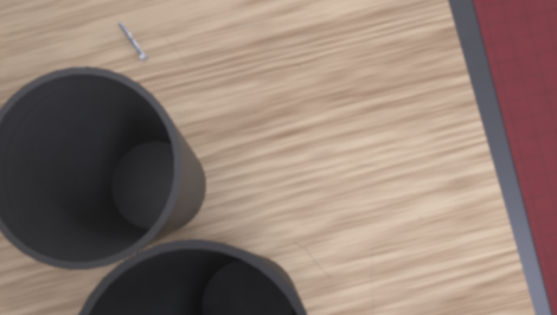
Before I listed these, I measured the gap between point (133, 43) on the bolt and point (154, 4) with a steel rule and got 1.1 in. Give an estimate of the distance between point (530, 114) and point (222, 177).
roughly 38.7 in

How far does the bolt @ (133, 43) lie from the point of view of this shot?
roughly 10.4 in

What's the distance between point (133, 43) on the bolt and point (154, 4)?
1.1 in

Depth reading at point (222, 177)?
roughly 9.8 in

